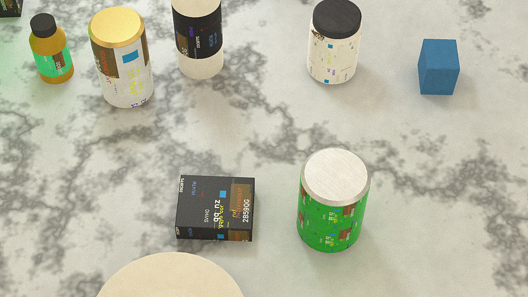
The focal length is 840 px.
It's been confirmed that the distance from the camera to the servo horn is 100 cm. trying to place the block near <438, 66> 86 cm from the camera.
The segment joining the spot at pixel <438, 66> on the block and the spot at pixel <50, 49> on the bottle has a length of 48 cm.
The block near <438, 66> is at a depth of 104 cm.
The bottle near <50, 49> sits 104 cm from the camera.
